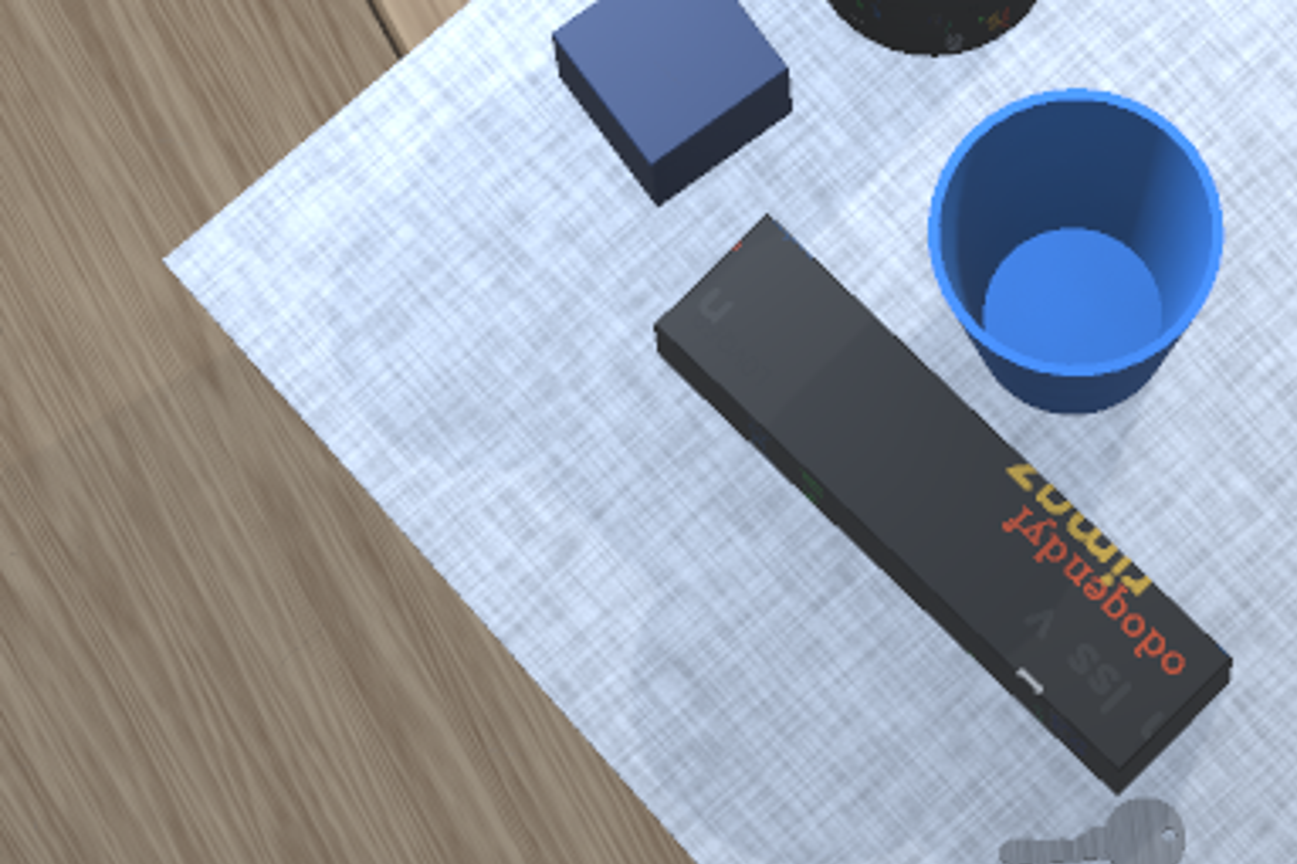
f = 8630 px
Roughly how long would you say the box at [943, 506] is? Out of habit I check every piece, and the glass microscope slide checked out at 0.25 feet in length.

0.6 feet

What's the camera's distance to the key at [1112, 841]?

7.9 feet

